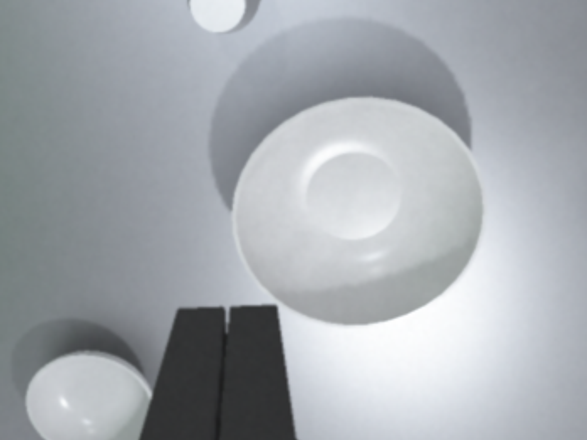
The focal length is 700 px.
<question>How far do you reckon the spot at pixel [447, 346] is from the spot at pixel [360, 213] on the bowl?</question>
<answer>15.3 cm</answer>
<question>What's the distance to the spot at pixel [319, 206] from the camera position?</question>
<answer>55.6 cm</answer>
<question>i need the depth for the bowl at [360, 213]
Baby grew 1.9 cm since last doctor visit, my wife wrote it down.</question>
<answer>55.8 cm</answer>
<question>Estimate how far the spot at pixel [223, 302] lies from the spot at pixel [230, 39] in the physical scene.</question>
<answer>22.3 cm</answer>
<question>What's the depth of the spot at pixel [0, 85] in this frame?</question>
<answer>51.8 cm</answer>
